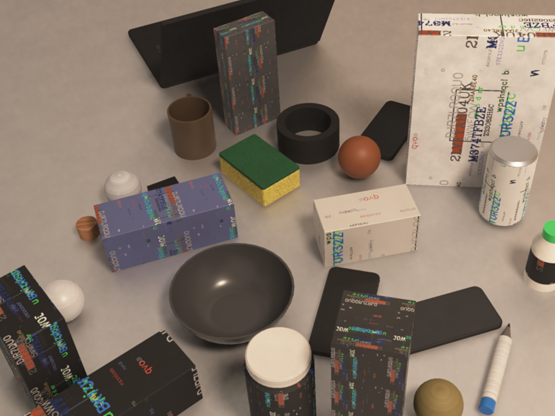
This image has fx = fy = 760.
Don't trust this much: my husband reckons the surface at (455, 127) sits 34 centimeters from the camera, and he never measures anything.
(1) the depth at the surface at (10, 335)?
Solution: Close to 80.5 centimeters.
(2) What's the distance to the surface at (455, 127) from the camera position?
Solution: Looks like 109.3 centimeters.
